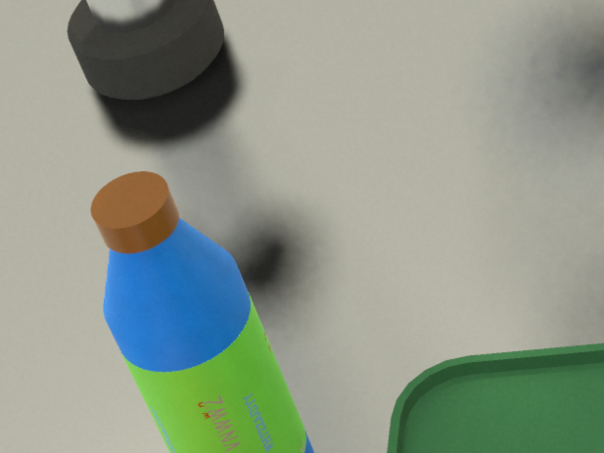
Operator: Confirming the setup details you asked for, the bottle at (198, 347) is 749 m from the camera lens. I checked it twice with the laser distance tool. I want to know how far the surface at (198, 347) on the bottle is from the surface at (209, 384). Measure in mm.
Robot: 19mm
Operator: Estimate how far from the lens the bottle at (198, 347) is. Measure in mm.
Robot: About 749mm, going by the photo. Is 749 m a typo?
